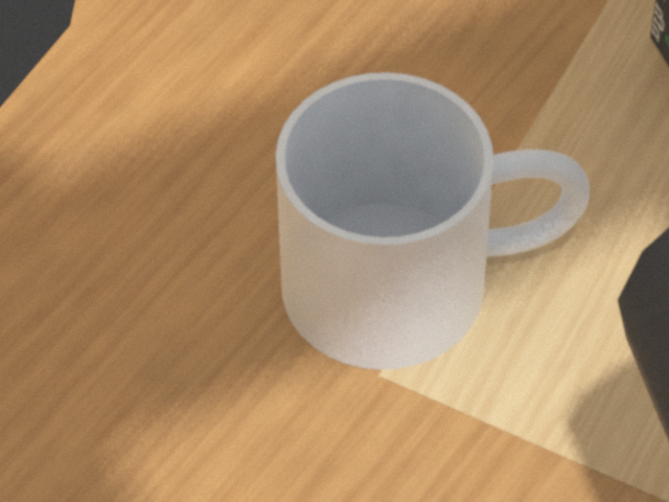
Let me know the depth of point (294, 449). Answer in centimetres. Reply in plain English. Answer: About 86.2 centimetres.
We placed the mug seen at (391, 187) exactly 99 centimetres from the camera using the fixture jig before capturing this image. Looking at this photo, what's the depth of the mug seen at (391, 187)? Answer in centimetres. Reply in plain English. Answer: 99 centimetres from the camera.
